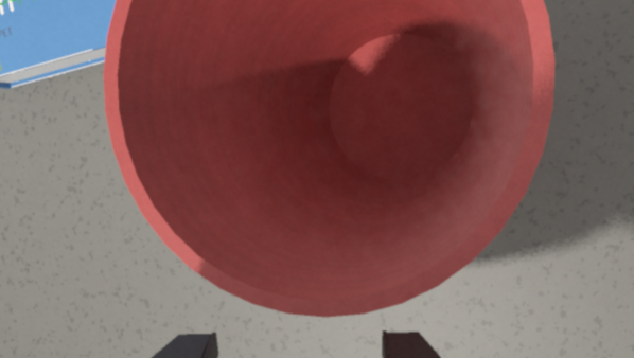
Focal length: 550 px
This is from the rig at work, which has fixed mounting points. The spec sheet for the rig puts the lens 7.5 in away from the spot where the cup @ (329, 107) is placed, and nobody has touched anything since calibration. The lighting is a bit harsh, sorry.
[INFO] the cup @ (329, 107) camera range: 7.5 in
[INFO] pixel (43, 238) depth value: 9.4 in
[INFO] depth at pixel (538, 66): 3.2 in
